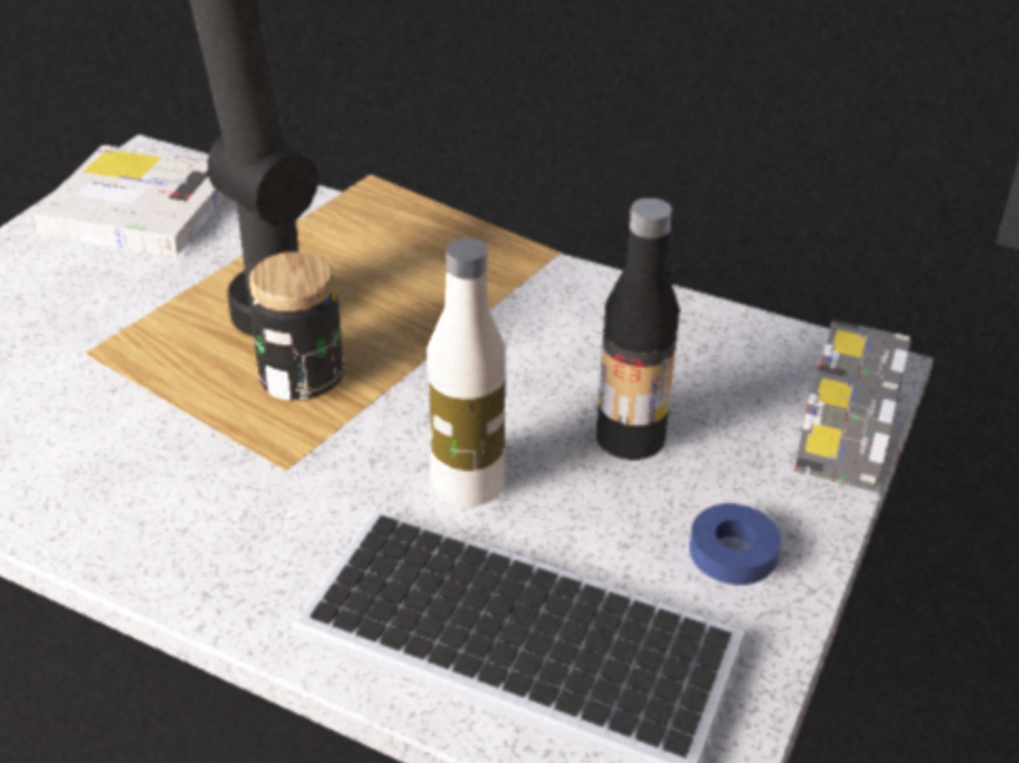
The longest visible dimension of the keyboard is 297 millimetres.
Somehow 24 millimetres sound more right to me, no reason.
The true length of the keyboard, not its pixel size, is 297 millimetres.
